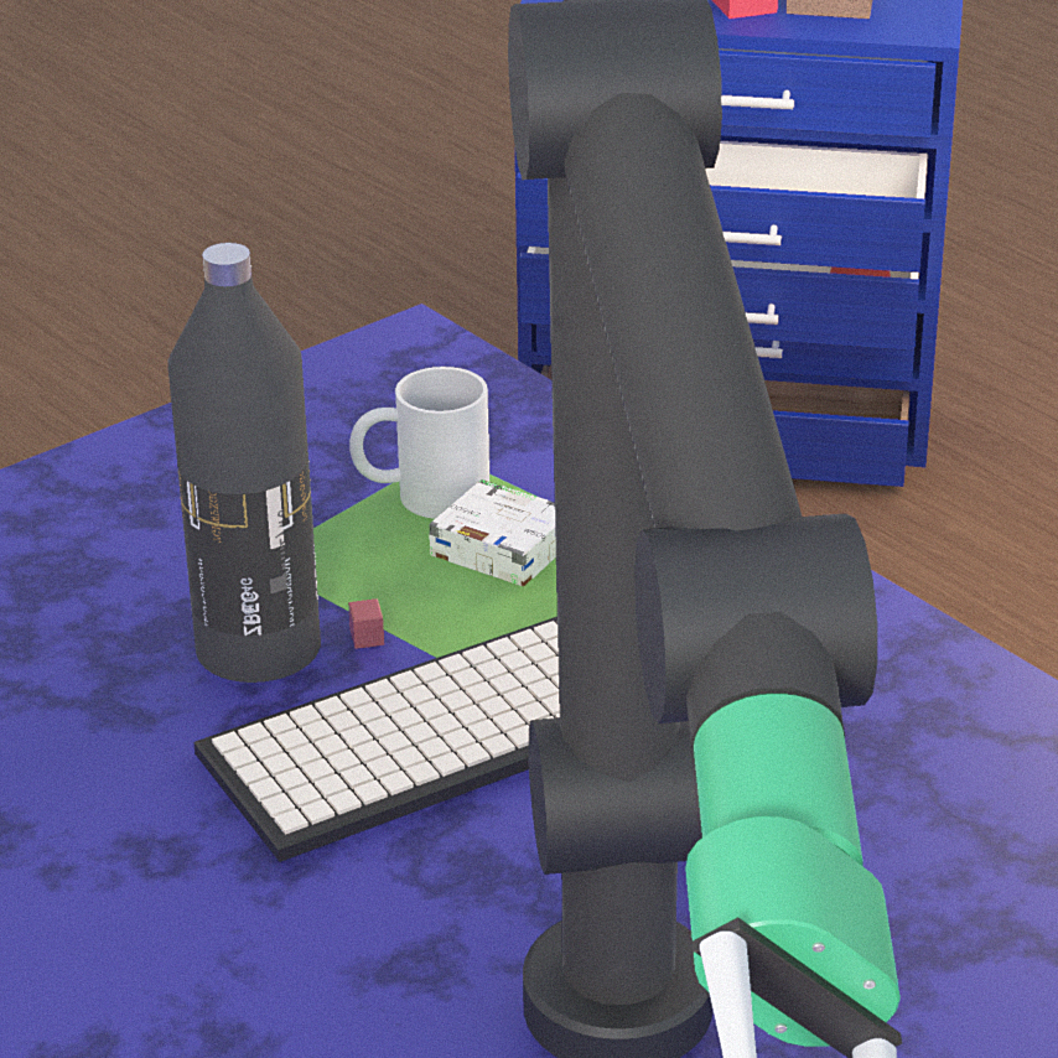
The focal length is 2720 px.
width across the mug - 0.3 feet.
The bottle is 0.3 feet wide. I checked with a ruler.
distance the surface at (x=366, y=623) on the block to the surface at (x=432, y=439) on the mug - 0.6 feet.
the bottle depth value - 6.3 feet.
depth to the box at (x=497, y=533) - 7 feet.
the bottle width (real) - 0.3 feet.
